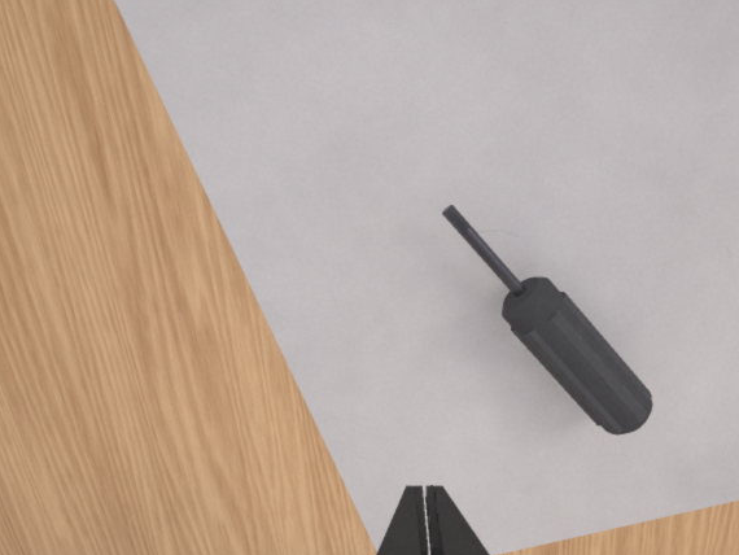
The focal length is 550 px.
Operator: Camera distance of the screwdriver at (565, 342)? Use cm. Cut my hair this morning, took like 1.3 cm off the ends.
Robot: 19.3 cm
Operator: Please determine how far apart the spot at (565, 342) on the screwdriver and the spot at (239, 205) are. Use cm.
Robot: 12.9 cm
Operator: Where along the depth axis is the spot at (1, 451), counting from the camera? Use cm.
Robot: 26.2 cm
